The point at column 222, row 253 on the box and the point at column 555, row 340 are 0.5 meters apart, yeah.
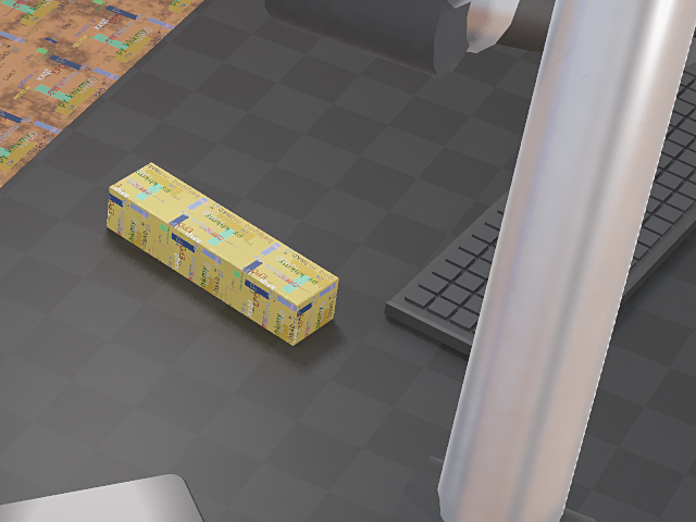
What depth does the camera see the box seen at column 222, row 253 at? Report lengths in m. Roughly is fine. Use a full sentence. The camera is separated from the box seen at column 222, row 253 by 1.8 meters.
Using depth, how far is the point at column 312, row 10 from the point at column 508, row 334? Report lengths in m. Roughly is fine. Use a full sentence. A straight line from the point at column 312, row 10 to the point at column 508, row 334 would be 0.2 meters long.
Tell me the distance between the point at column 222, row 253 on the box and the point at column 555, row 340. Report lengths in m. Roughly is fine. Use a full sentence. The point at column 222, row 253 on the box and the point at column 555, row 340 are 0.5 meters apart.
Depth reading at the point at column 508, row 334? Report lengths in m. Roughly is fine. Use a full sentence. The point at column 508, row 334 has a depth from the camera of 1.3 meters.
